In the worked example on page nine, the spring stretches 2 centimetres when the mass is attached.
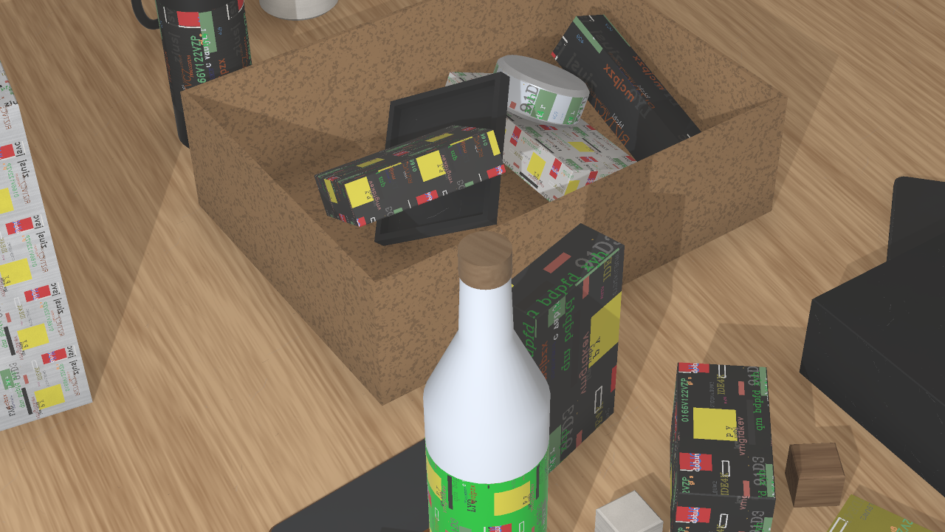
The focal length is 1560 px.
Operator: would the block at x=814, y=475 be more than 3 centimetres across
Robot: Yep.
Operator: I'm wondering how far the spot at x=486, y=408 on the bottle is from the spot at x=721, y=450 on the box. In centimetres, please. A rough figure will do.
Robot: ~22 centimetres
